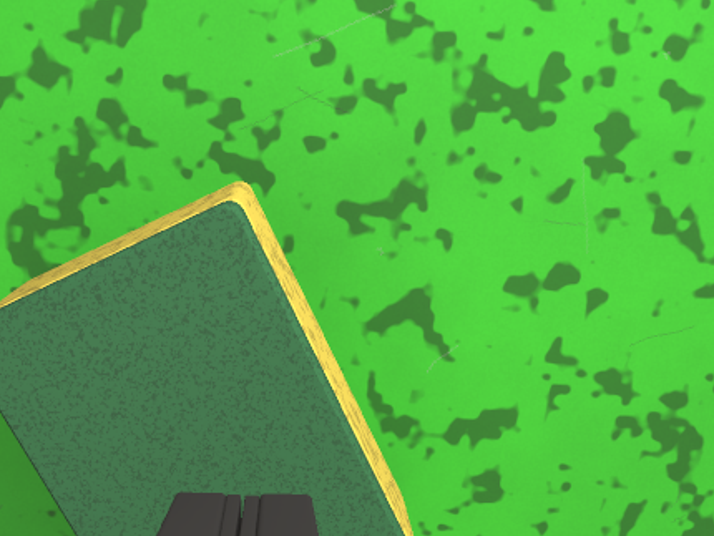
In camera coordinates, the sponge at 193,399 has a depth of 141 mm.
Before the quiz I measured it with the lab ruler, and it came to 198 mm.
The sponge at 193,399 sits 198 mm from the camera.
